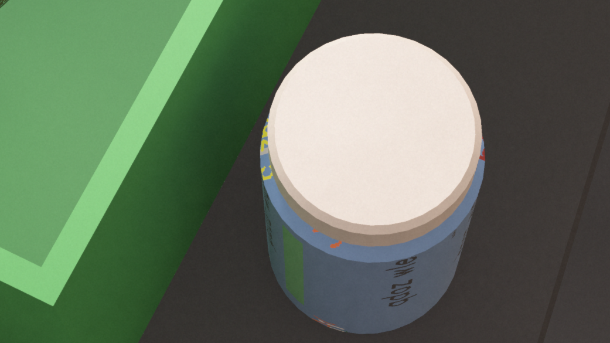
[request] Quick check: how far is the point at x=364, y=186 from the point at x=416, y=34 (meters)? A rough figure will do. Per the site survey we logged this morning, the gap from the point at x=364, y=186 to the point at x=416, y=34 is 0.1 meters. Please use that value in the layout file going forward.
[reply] 0.1 meters.
